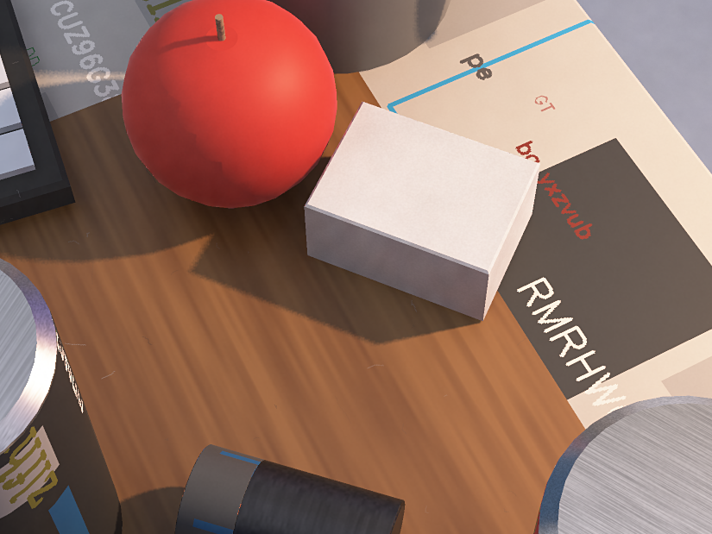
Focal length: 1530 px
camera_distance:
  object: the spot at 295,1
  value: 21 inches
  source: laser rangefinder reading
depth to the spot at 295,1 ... 21 inches
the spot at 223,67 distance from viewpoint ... 19.1 inches
